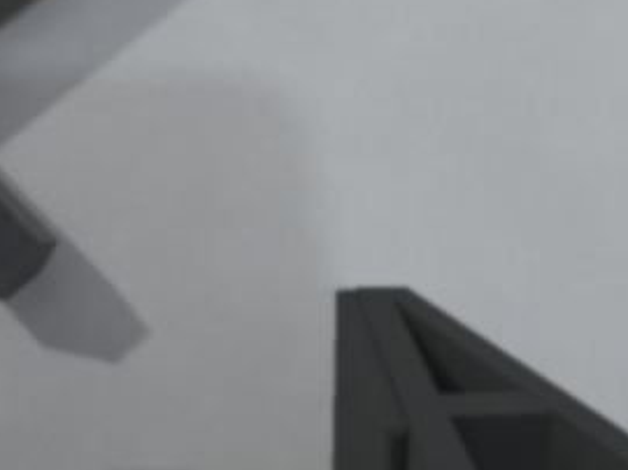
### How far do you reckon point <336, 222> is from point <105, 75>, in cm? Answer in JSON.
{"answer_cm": 2.6}

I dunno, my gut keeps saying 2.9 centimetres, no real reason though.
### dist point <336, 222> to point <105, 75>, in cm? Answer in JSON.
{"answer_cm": 2.6}

